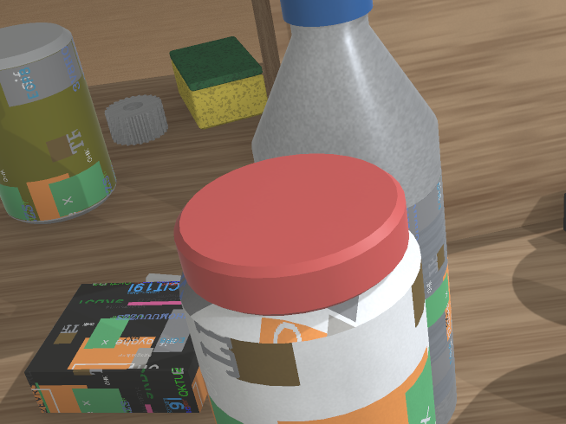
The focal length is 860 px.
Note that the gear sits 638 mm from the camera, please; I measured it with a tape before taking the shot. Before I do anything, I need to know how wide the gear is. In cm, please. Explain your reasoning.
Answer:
Depth = 63.8 cm (as stated)
Endpoints: (109, 127), (164, 113)
Size in pixels = √((164 - 109)² + (127 - 113)²) = 57 px
True size = depth × size in pixels / focal length = 63.8 × 57 / 860 = 4.2 cm
